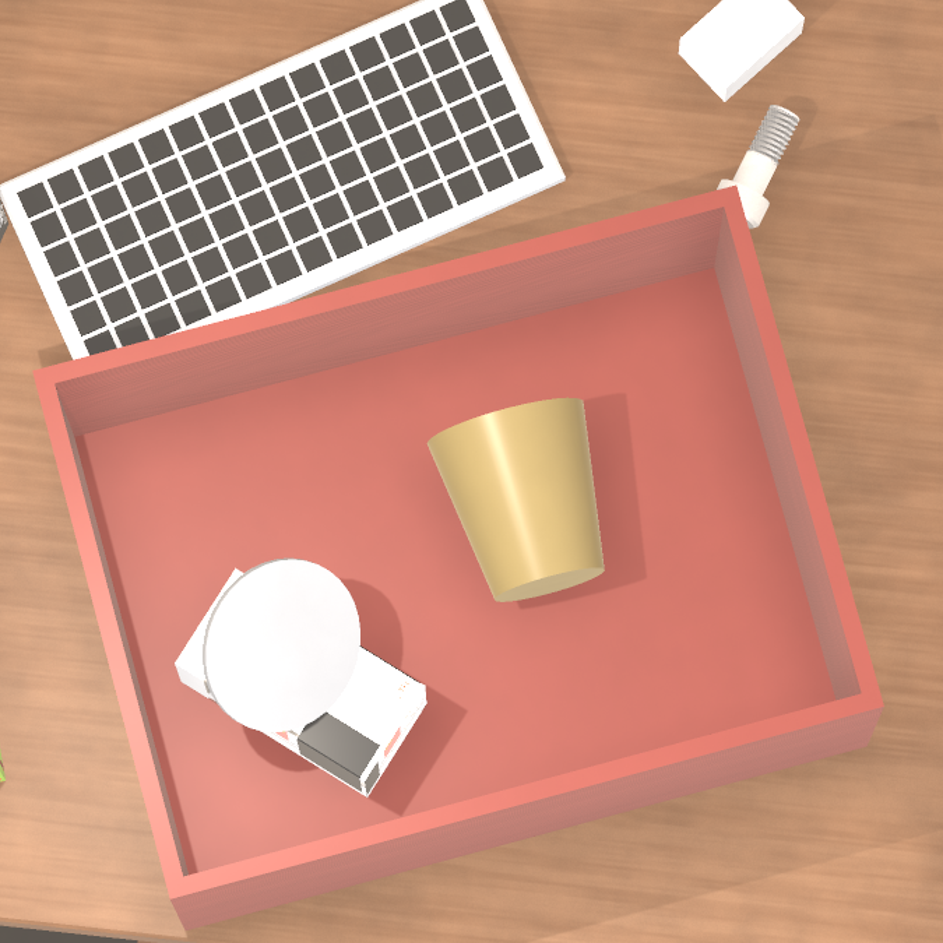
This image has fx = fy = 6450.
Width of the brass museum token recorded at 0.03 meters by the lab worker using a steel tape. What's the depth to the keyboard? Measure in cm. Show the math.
Real size: about 13.0 cm
Opposite edges: (236, 82), (325, 285)
Size in the image = sqrt((325 - 236)^2 + (285 - 82)^2) = 222 px
Distance = focal length * real size / size in the image = 6450 * 13.0 / 222 = 377.7 cm
